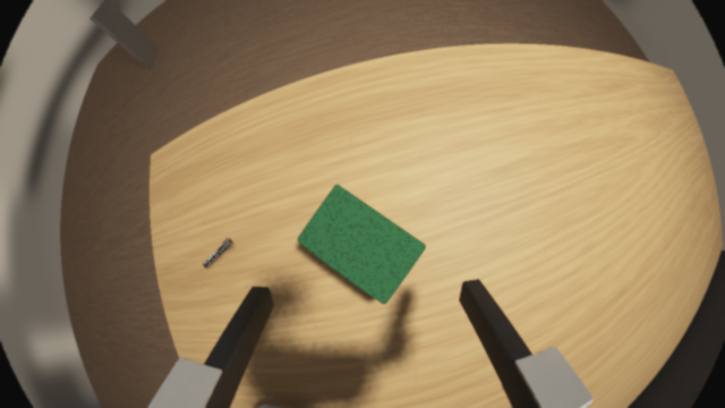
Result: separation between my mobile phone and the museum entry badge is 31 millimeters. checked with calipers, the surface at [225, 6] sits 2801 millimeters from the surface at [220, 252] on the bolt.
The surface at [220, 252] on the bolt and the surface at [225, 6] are 2801 millimeters apart.
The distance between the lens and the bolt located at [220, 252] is 223 millimeters.
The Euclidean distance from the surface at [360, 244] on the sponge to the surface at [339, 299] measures 70 millimeters.
